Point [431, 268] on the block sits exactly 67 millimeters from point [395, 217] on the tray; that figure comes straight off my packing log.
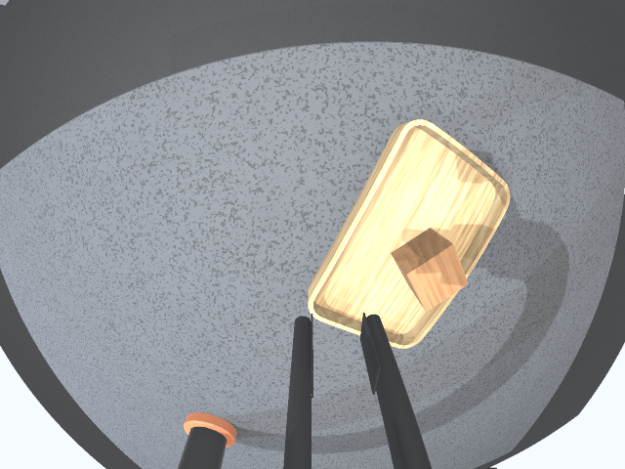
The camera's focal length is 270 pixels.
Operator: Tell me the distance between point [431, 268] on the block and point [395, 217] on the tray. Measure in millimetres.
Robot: It comes to 67 millimeters.
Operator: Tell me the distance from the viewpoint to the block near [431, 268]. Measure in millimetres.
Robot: The depth is 230 millimeters.
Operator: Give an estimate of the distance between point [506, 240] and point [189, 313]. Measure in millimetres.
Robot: Straight line: 421 millimeters.
